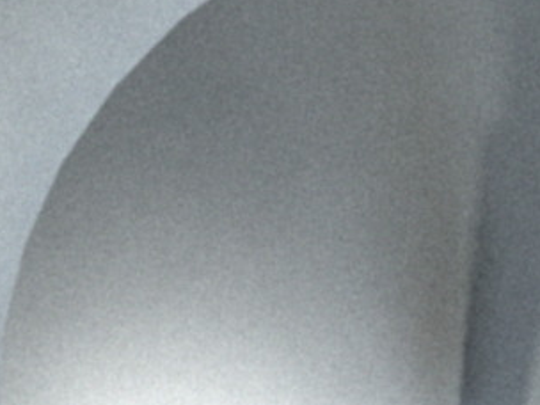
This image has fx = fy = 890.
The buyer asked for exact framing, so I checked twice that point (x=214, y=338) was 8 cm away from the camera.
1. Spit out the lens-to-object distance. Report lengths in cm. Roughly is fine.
8 cm.
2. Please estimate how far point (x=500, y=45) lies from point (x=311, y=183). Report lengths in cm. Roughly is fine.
Around 2 cm.
